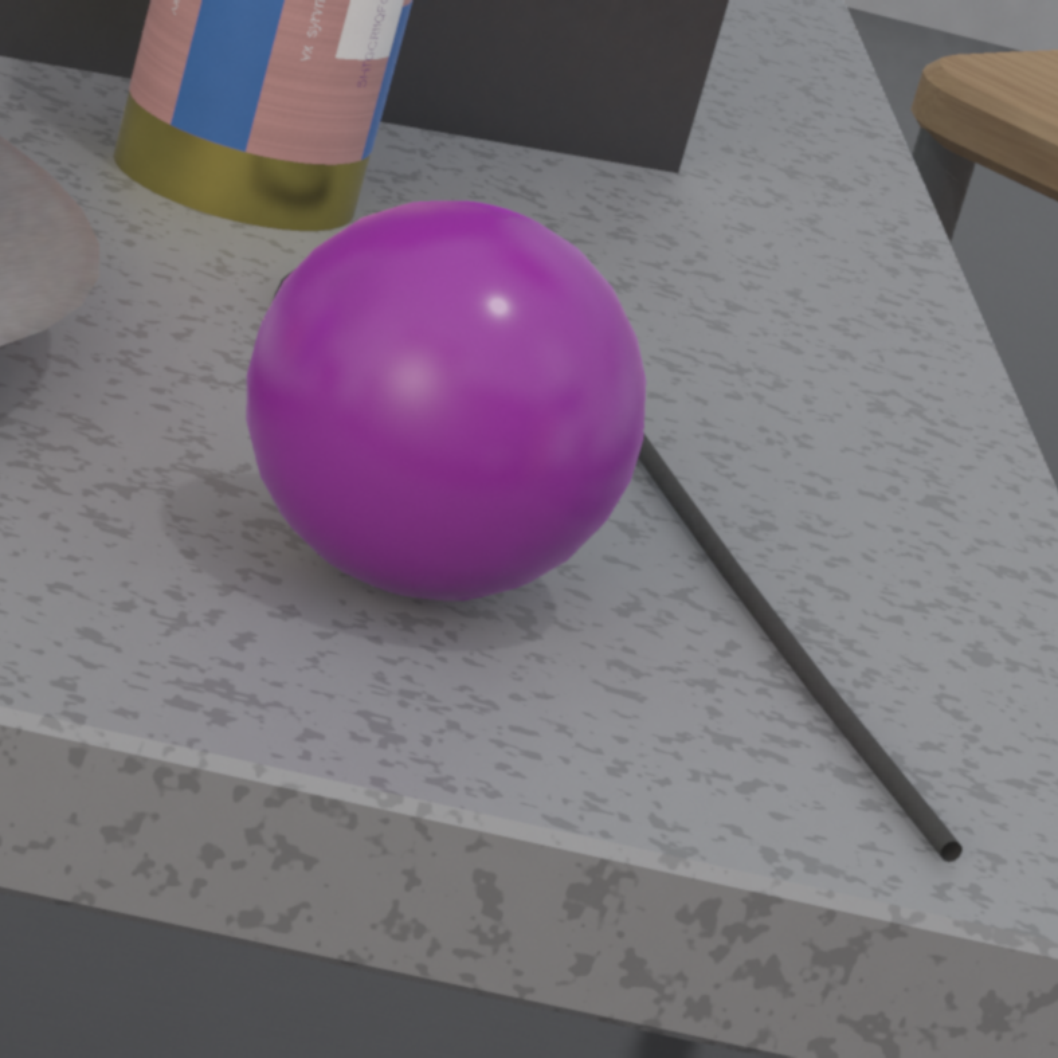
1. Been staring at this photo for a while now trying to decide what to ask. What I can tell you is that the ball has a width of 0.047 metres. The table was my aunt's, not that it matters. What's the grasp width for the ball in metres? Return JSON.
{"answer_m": 0.047}
